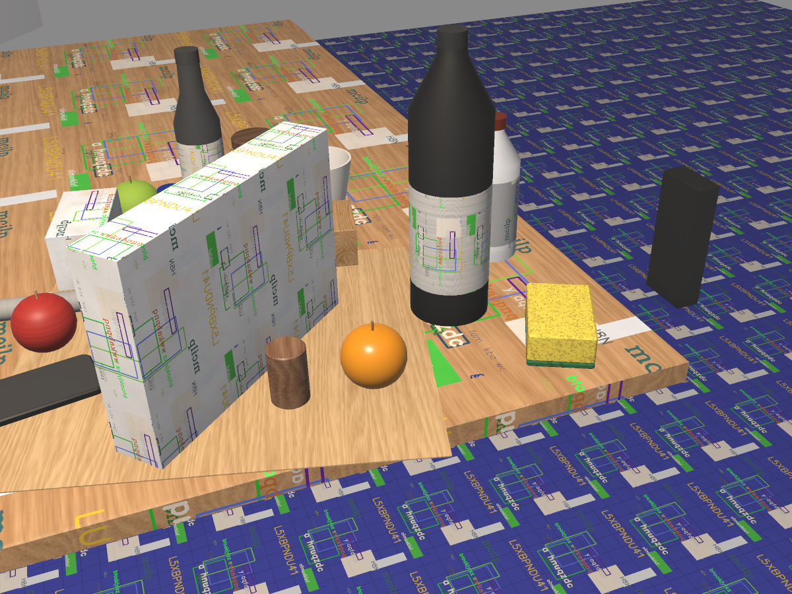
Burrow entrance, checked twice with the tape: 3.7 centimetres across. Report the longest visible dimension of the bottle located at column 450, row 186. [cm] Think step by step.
Depth ≈ 87.3 cm
Edge pixels: (451, 24), (451, 326)
Size in the image = 326 - 24 = 302 px
Focal length ≈ 850 px
Actual size = depth · size in the image / focal length = 87.3 · 302 / 850 = 31.0 cm
